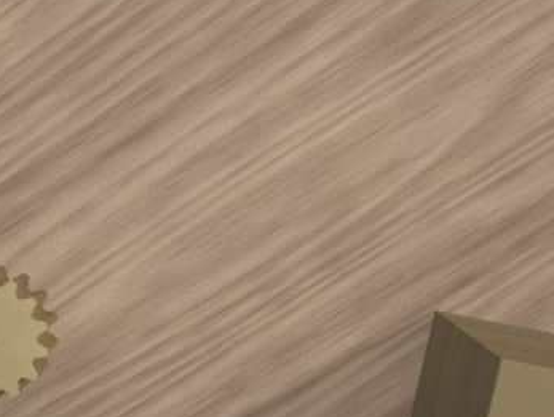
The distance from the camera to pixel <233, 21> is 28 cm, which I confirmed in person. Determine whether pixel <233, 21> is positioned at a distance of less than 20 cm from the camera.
no
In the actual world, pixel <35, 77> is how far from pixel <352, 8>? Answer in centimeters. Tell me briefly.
15 cm
